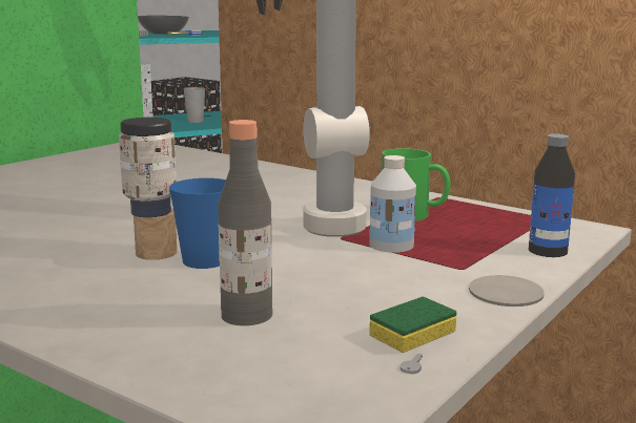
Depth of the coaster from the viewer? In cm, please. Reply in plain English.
In camera coordinates, the coaster has a depth of 98.6 centimeters.
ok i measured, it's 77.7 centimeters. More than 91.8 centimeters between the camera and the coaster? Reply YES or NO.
NO
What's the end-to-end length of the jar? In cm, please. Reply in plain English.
The span of the jar along its longest direction is 8.7 centimeters.
